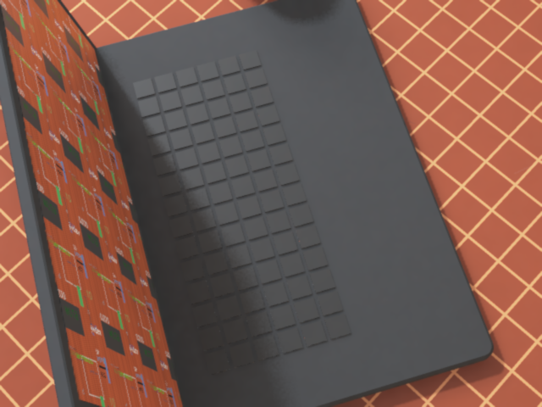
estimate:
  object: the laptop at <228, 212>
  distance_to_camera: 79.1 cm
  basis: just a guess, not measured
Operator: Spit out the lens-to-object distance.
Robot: 68.6 cm
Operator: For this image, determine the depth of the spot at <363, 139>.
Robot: 70.8 cm
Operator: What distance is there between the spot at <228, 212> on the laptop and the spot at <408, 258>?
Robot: 14.8 cm
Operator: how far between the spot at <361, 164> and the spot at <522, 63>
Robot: 17.8 cm
